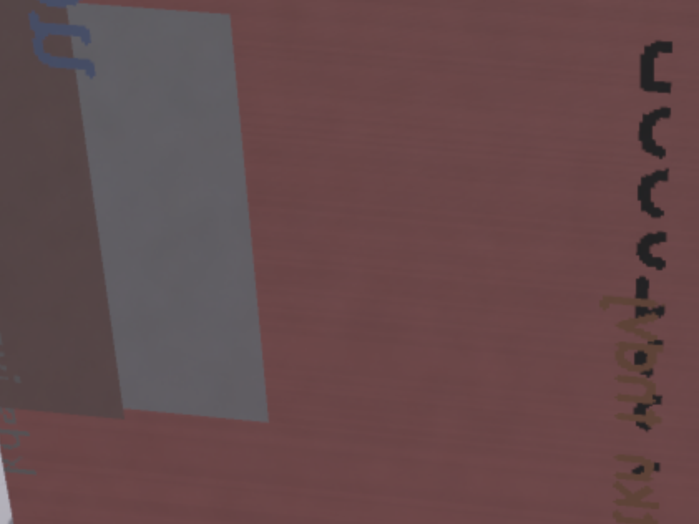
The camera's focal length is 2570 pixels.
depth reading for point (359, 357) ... 10.8 inches
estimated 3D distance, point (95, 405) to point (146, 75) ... 1.9 inches
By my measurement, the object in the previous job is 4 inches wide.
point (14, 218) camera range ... 10.7 inches
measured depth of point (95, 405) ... 11.3 inches
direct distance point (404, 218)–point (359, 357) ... 0.8 inches
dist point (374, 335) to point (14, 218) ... 1.6 inches
